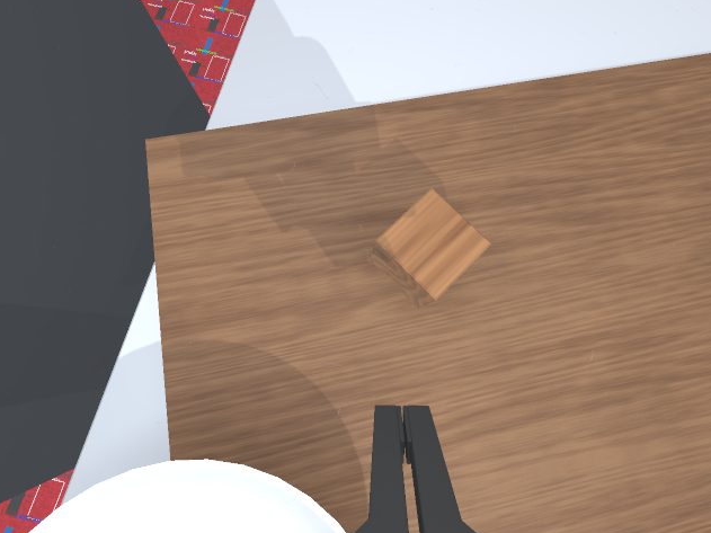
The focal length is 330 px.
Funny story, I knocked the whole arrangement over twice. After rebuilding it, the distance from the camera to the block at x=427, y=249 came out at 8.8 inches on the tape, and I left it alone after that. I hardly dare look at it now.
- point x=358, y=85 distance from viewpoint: 12.6 inches.
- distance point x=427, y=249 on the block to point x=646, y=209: 9.1 inches.
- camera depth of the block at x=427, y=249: 8.8 inches.
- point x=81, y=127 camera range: 28.3 inches.
